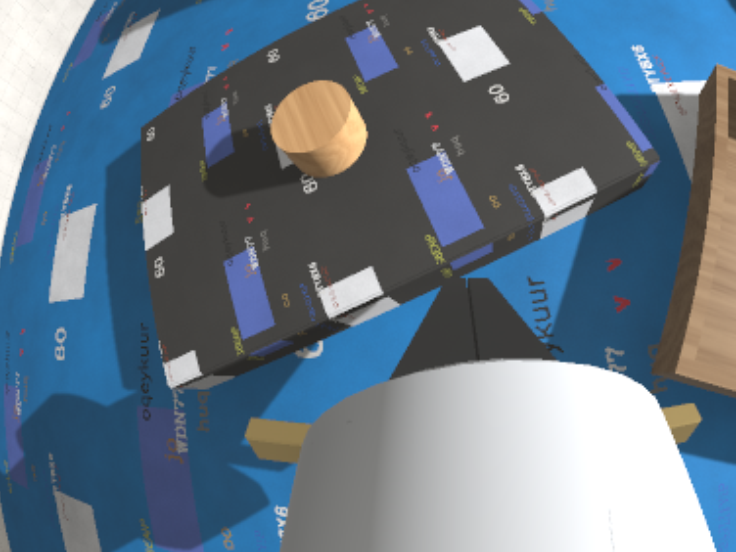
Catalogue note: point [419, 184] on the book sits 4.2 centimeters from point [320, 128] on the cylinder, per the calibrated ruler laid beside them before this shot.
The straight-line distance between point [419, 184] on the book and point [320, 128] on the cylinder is 4.2 centimeters.
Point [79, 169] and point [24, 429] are 20.7 centimeters apart.
